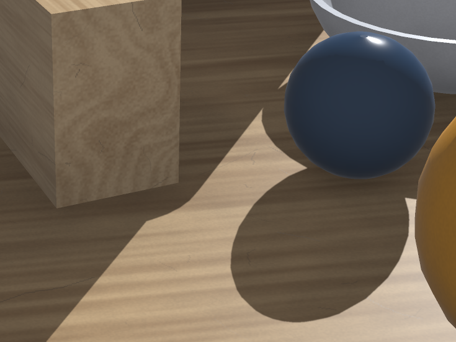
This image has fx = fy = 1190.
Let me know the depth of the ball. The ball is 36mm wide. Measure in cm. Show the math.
True size ≈ 3.6 cm (given)
Edge pixels: (284, 105), (434, 105)
Size in pixels = 434 - 284 = 150 px
Depth = focal length * true size / size in pixels = 1190 * 3.6 / 150 = 28.6 cm
